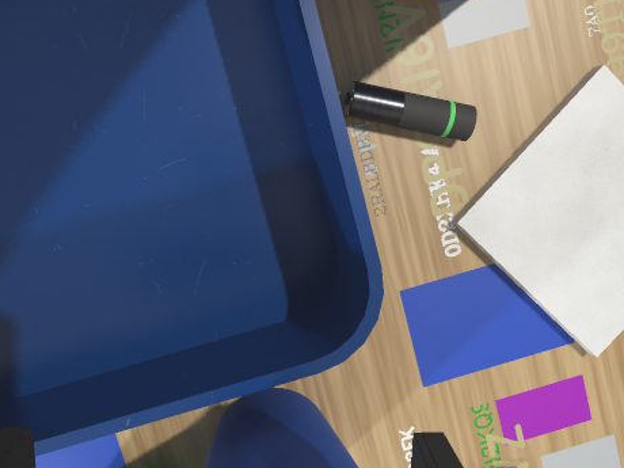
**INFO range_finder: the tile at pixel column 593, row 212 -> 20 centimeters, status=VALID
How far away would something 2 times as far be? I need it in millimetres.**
It works out to 400 millimetres.

